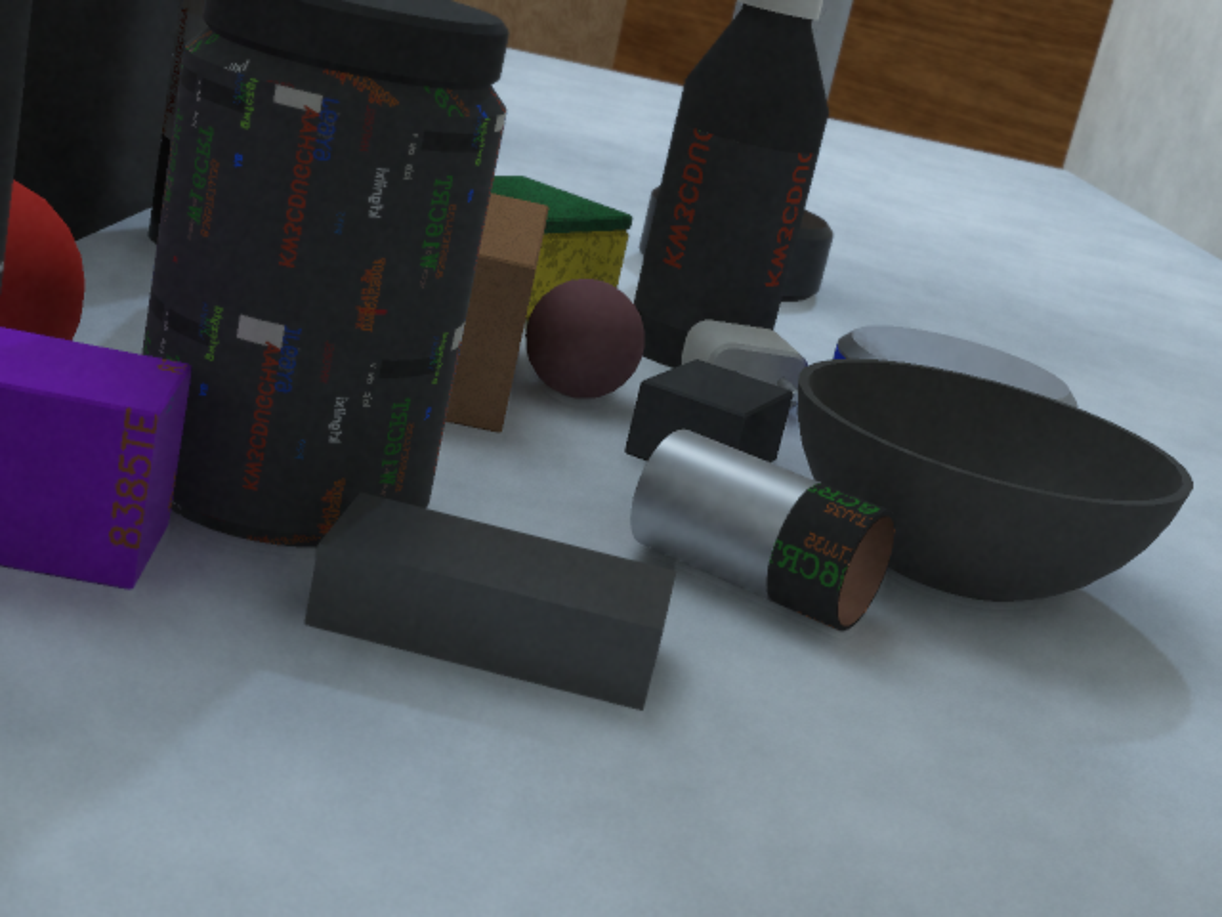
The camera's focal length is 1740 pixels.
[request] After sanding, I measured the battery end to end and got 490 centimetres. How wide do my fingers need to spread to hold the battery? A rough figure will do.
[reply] Roughly 3 centimetres
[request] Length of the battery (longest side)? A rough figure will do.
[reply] I think there's been a mix-up: it looks like 7 centimetres, not 490 centimetres.
